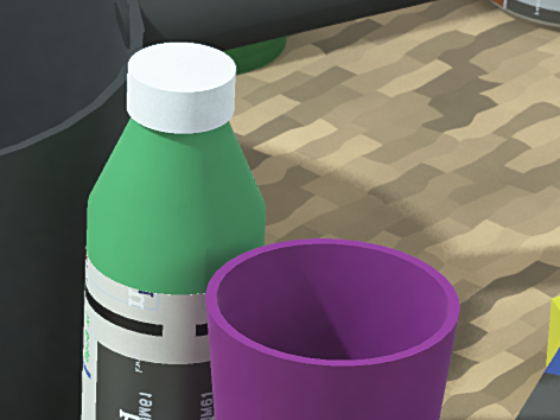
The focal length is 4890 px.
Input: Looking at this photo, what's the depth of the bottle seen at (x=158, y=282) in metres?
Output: 1.37 m
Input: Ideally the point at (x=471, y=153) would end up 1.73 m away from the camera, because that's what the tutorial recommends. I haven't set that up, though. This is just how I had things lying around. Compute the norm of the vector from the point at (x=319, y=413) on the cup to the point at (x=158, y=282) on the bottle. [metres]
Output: 0.08 m
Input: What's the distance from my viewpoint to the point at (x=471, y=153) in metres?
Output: 1.63 m
